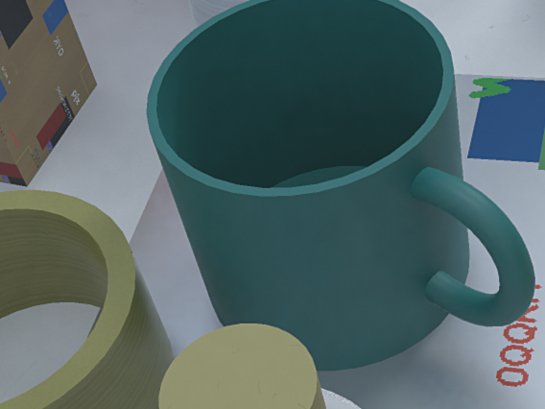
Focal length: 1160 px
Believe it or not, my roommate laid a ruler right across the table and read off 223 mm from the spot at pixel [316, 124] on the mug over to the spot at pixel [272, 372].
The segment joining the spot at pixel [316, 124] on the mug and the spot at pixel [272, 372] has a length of 223 mm.
